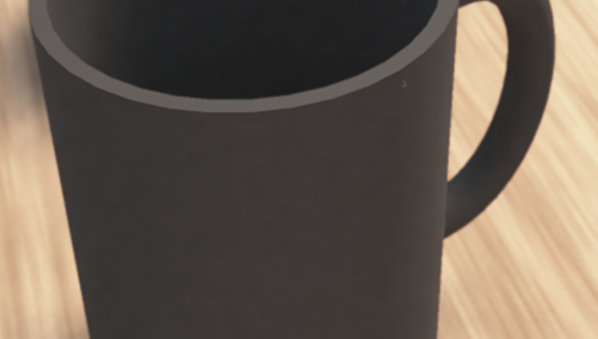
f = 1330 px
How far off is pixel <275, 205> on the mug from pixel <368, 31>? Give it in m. I'd say 0.062 m.
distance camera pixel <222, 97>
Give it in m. It's roughly 0.275 m from the lens.
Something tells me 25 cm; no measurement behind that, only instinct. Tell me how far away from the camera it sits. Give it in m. That's 0.275 m.
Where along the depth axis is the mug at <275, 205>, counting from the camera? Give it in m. 0.205 m from the camera.
